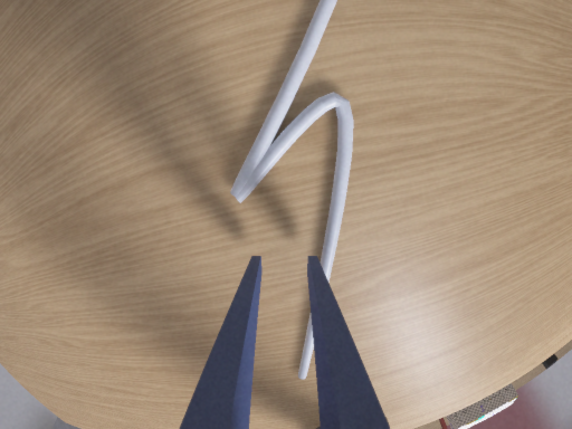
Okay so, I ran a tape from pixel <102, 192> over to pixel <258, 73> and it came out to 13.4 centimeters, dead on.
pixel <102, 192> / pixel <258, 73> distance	13.4 centimeters.
